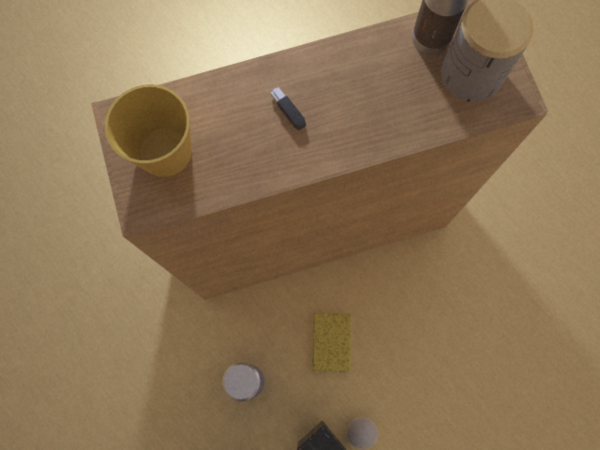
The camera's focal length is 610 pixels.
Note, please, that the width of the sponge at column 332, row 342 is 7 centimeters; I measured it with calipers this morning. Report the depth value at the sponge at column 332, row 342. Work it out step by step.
Actual size ≈ 7.0 cm, as given
Opposite edges: (313, 342), (350, 342)
Size in the image = 350 - 313 = 37 px
Depth = focal length · actual size / size in the image = 610 · 7.0 / 37 = 115.4 cm
